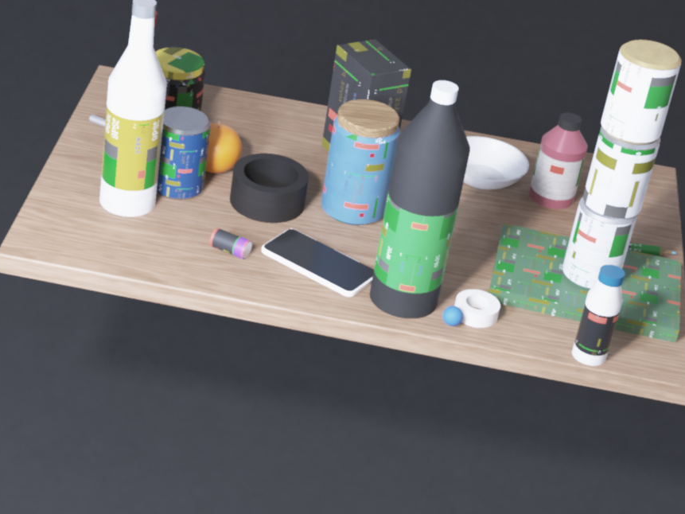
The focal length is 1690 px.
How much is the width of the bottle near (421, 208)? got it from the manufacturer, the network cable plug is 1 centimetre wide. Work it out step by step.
Distance from the camera ≈ 206.3 cm
Endpoints: (388, 192), (457, 206)
Size in the image = √((457 − 388)² + (206 − 192)²) = 70 px
True size = distance from the camera × size in the image ÷ focal length = 206.3 × 70 ÷ 1690 = 8.5 cm
